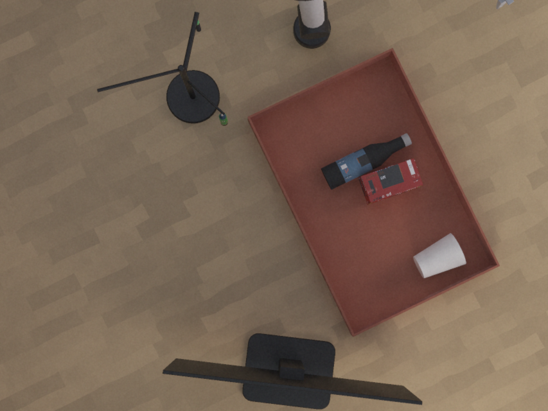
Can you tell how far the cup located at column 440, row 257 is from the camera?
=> 2.77 metres.
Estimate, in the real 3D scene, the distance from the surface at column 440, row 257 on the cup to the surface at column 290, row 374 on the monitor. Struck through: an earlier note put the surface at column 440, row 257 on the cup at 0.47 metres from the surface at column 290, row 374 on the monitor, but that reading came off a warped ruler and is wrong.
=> 0.5 metres.
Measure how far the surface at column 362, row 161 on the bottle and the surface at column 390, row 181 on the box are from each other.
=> 0.09 metres.
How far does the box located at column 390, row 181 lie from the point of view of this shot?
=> 2.78 metres.
